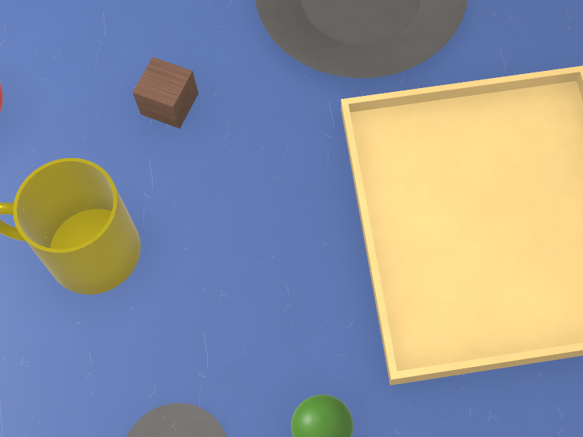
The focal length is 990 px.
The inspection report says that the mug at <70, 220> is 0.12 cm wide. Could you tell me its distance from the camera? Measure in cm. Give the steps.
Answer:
0.12 cm can't be right, so I'll go by the picture.
True size: about 12.0 cm
Edges: (24, 179), (133, 269)
Apparent size = sqrt((133 - 24)^2 + (269 - 179)^2) = 141 px
Distance = focal length * true size / apparent size = 990 * 12.0 / 141 = 84.3 cm
